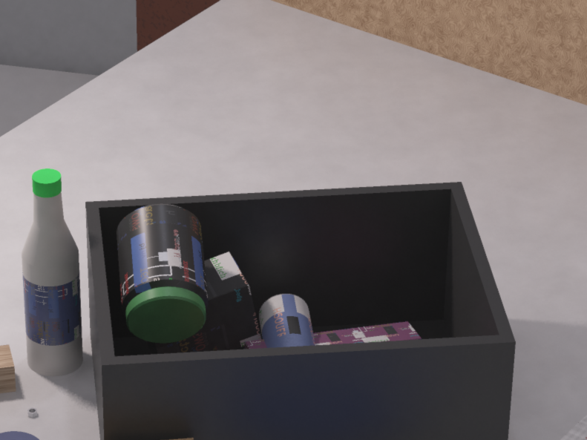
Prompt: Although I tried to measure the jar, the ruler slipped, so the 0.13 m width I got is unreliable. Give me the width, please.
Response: approx. 0.09 m

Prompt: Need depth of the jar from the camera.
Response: approx. 2.53 m

